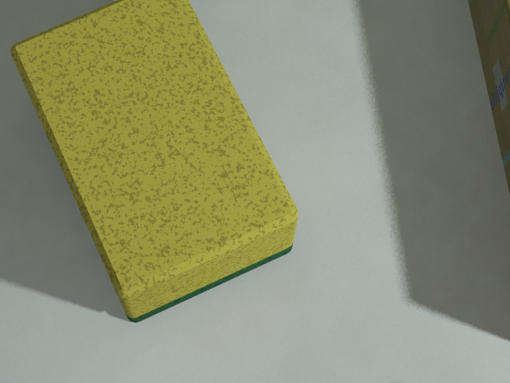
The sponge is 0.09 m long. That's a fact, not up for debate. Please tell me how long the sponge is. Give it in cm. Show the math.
Physical size: about 9.0 cm, as given
No estimate is needed, so the answer is 9.0 cm.
